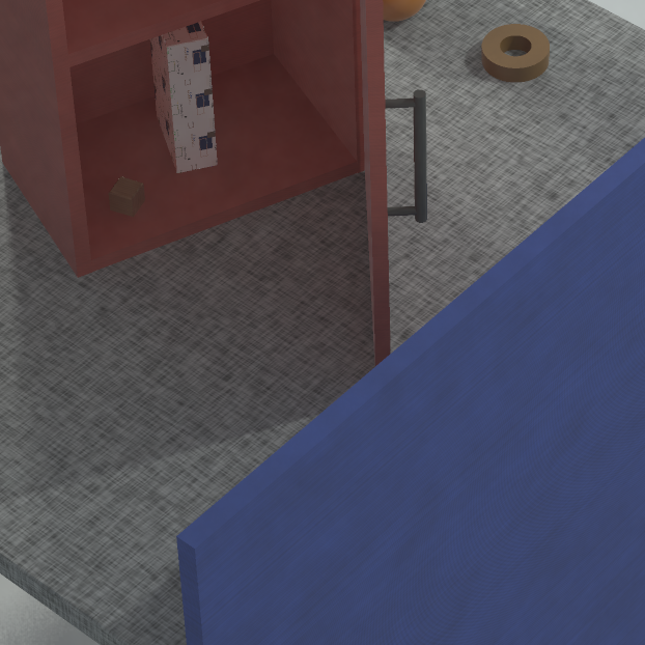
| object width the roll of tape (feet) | 0.2 |
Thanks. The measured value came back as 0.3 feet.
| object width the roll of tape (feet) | 0.3 |
